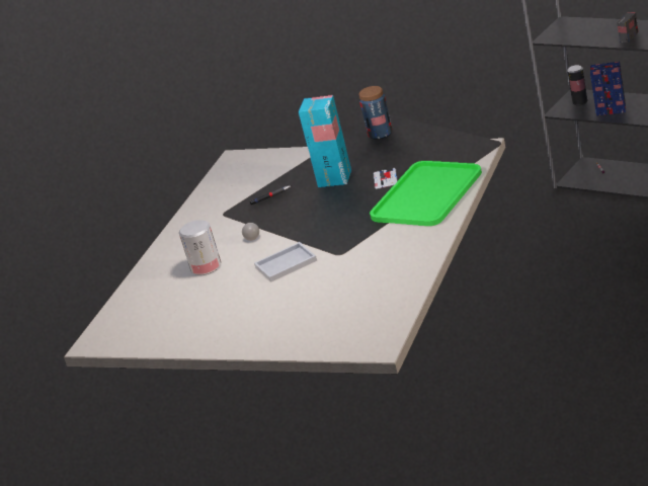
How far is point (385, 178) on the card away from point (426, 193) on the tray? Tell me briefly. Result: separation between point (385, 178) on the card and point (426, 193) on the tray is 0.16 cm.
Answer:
0.16 cm can't be right. It looks like about 0.16m.
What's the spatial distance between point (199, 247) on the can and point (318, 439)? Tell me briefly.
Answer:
They're about 1.13m apart.
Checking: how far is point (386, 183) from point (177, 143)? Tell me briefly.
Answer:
I get 2.88m.
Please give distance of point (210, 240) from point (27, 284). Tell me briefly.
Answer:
The distance is about 2.34m.
